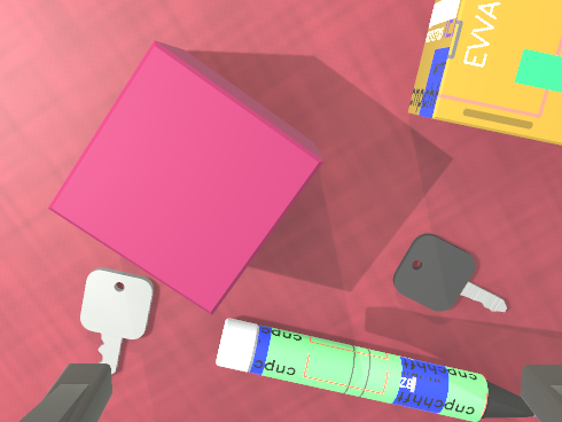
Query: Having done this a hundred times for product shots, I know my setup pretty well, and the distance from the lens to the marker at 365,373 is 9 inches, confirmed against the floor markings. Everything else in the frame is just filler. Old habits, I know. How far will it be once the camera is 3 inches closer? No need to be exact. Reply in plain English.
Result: That comes to 6 inches.
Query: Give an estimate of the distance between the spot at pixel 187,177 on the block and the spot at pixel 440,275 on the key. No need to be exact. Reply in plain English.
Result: 4 inches
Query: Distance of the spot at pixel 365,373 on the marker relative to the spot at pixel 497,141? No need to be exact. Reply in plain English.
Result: 4 inches
